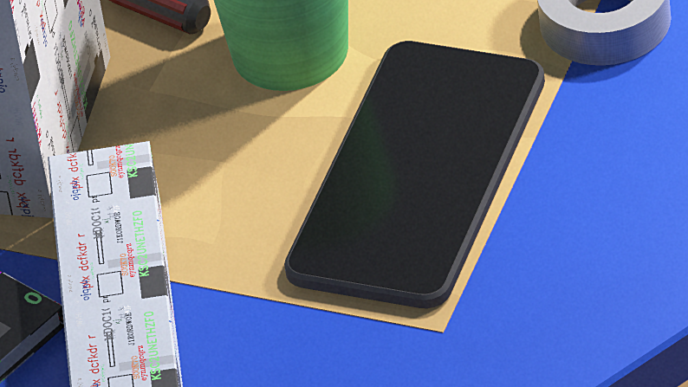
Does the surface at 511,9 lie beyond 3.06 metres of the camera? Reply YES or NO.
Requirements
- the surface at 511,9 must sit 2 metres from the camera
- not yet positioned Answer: NO
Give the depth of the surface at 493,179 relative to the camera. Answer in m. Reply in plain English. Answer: The surface at 493,179 is at a depth of 2.14 metres.
